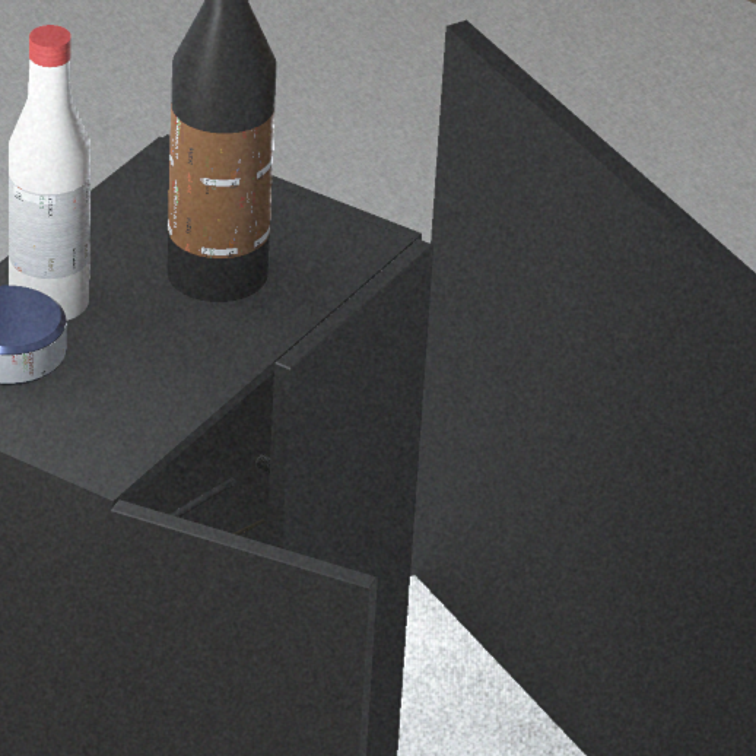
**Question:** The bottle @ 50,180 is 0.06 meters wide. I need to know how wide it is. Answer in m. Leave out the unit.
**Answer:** 0.06

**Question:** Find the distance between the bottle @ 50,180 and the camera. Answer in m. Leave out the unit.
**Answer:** 3.31

